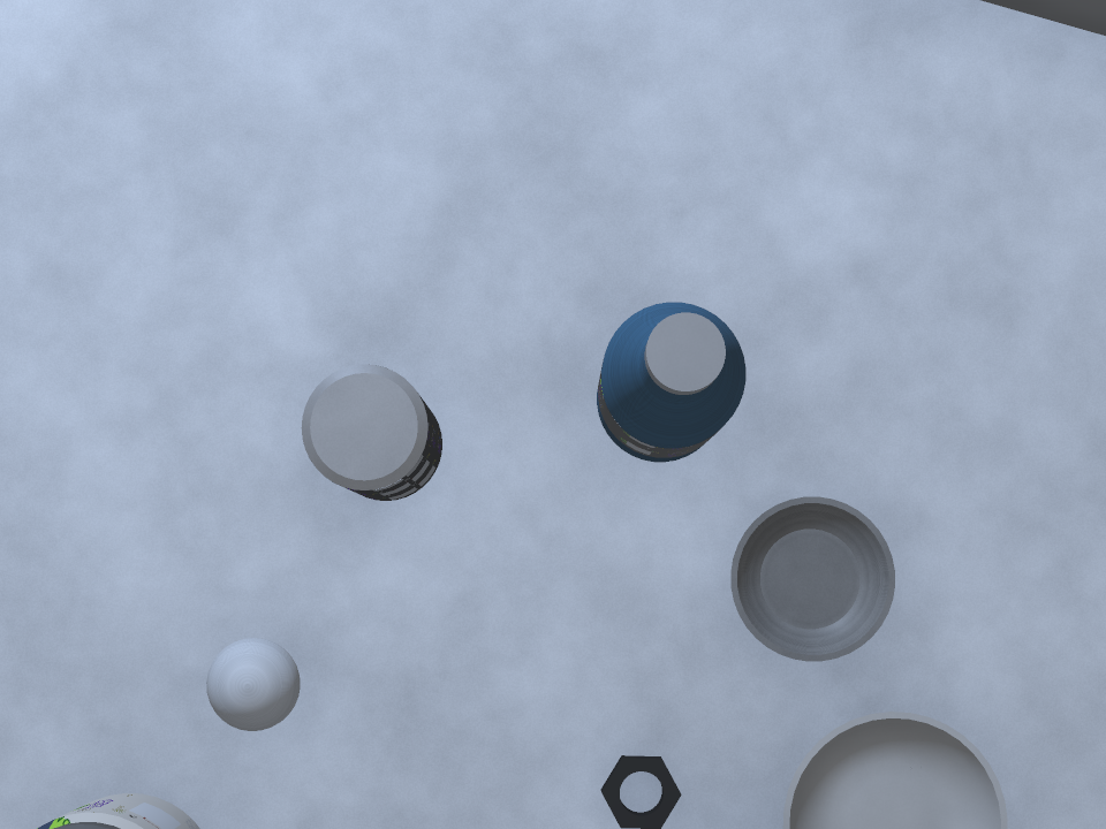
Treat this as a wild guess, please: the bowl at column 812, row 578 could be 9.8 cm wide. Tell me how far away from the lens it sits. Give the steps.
True size ≈ 7.6 cm
Edges: (754, 521), (871, 637)
Apparent size = sqrt((871 - 754)^2 + (637 - 521)^2) = 165 px
Focal length ≈ 2400 px
Depth = focal length * true size / apparent size = 2400 * 7.6 / 165 = 110.5 cm
